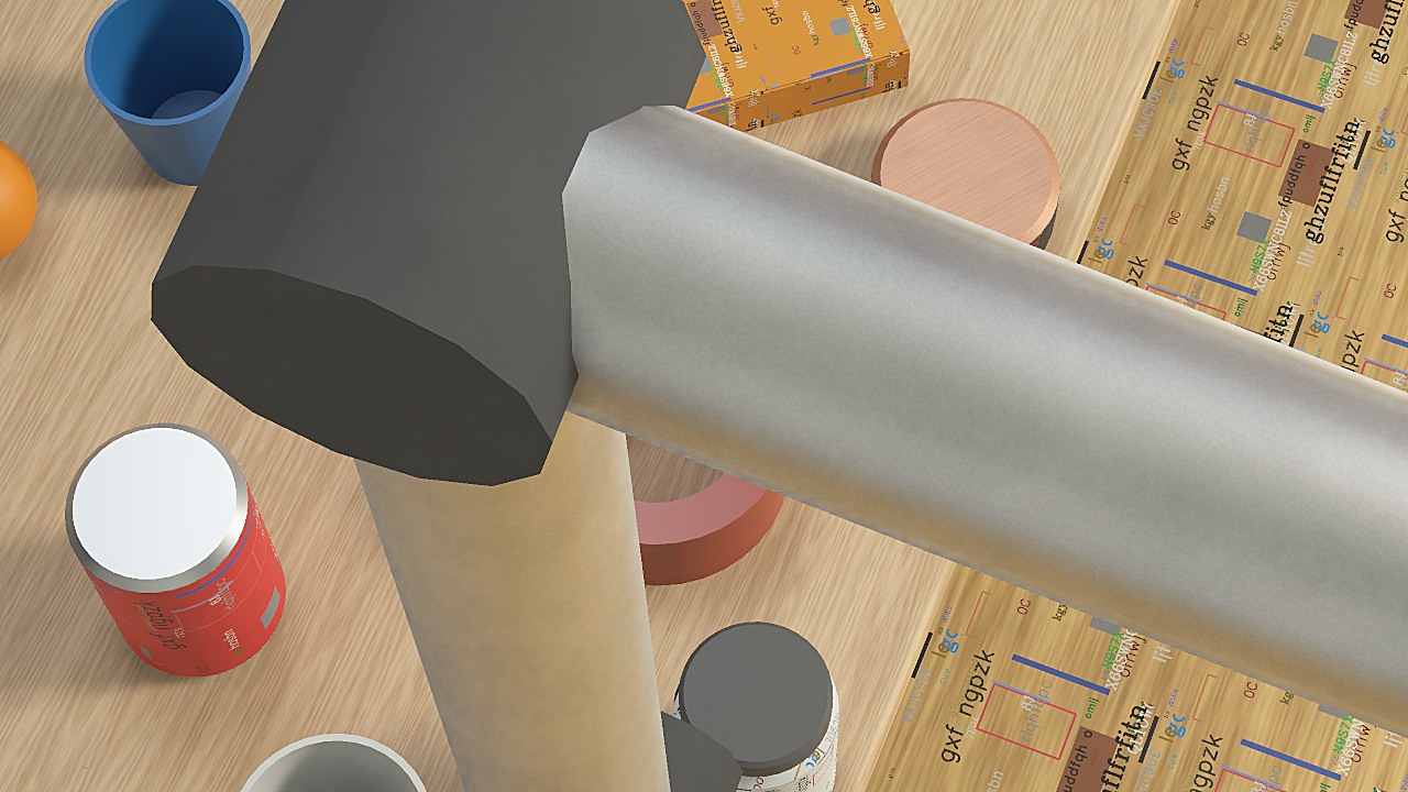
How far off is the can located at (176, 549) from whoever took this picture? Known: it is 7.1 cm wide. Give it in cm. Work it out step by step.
True span ≈ 7.1 cm (given)
Edges: (97, 590), (257, 510)
Span in the image = √((257 - 97)² + (590 - 510)²) = 179 px
Focal length ≈ 2980 px
Depth = focal length · true span / span in the image = 2980 · 7.1 / 179 = 118.2 cm
